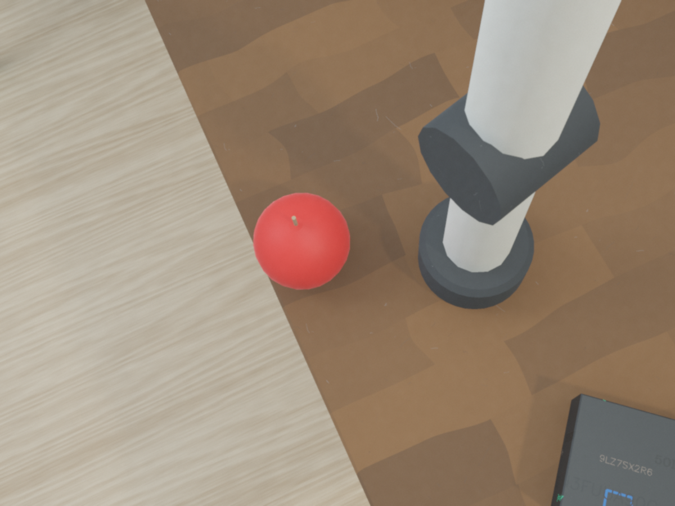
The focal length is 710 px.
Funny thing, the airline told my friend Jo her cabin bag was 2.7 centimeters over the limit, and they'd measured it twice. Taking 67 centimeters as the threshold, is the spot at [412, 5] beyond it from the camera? no
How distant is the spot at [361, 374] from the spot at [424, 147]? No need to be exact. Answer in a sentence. In the real scene, the spot at [424, 147] and the spot at [361, 374] are separated by 18 centimeters, point to point.
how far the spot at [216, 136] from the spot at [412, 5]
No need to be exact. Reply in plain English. Straight-line distance, the spot at [216, 136] to the spot at [412, 5]: 19 centimeters.
